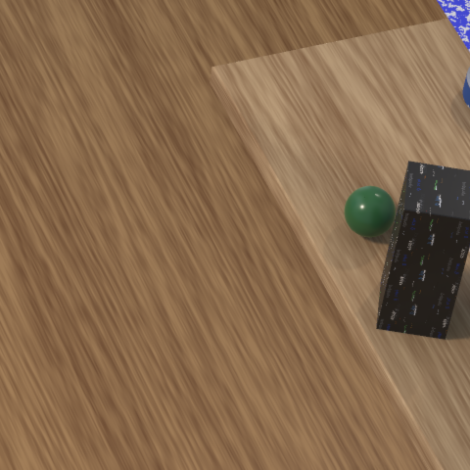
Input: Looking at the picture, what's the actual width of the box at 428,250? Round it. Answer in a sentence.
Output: It measures about 8 centimetres.
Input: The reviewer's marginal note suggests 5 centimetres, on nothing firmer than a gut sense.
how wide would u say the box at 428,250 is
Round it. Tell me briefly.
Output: Probably around 8 centimetres.
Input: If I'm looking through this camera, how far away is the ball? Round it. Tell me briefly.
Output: 307 centimetres from the camera.
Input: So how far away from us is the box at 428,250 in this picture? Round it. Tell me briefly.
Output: 293 centimetres, roughly.
